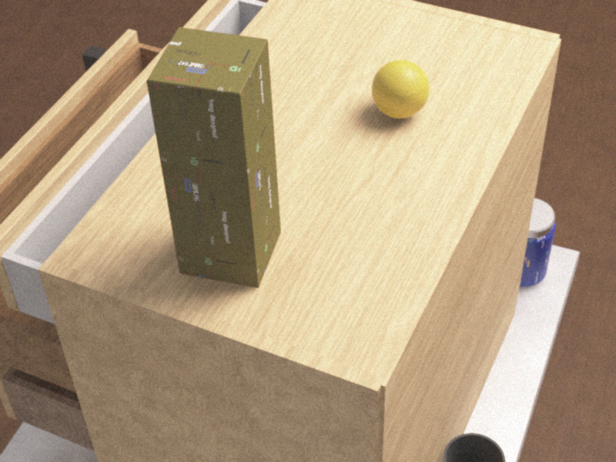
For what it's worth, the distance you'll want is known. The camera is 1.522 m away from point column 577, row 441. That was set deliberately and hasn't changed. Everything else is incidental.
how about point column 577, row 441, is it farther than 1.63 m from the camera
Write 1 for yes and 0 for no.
0
